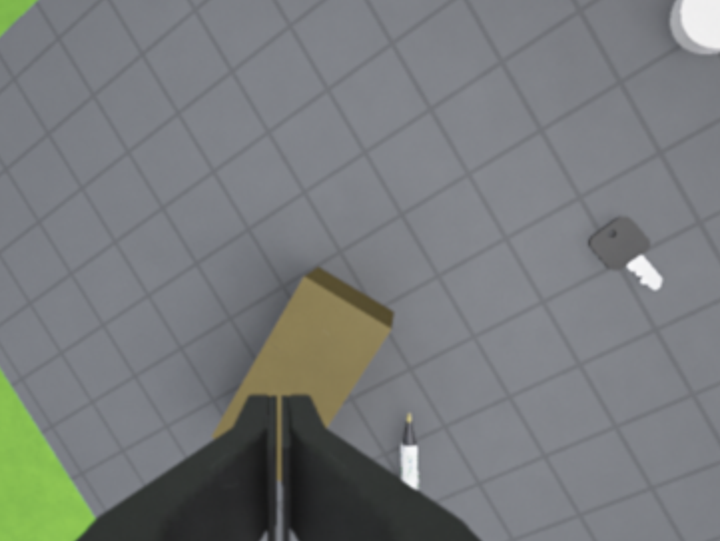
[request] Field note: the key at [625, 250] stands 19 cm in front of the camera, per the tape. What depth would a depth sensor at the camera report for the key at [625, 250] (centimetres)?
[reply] 19
